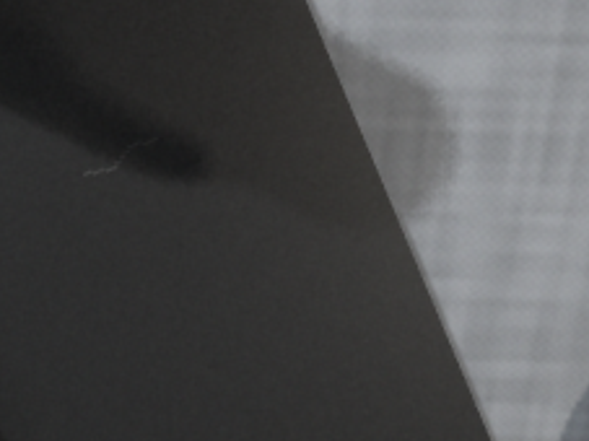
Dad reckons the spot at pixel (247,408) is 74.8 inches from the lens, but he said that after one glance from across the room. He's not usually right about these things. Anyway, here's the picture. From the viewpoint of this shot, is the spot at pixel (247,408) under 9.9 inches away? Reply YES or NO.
YES
